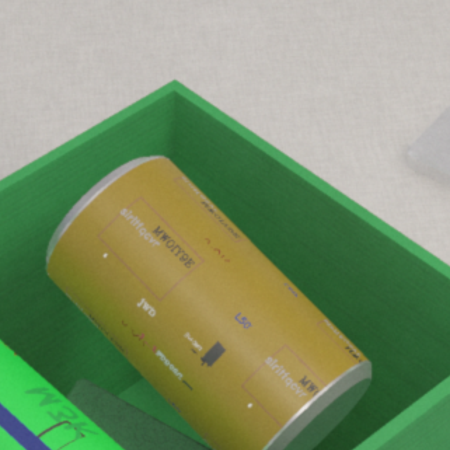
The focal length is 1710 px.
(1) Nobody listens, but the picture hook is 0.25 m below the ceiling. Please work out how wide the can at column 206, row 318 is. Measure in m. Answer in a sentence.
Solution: In reality, the can at column 206, row 318 is 0.06 m wide.
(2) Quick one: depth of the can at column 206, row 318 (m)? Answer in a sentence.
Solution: Seen from the camera, the can at column 206, row 318 lies at a depth of 0.63 m.
